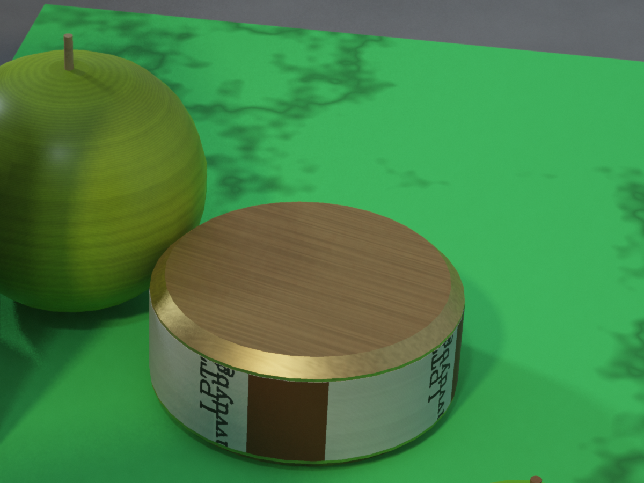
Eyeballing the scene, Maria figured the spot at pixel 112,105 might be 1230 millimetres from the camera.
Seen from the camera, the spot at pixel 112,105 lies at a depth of 560 millimetres.
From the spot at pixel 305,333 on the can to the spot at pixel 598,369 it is 99 millimetres.
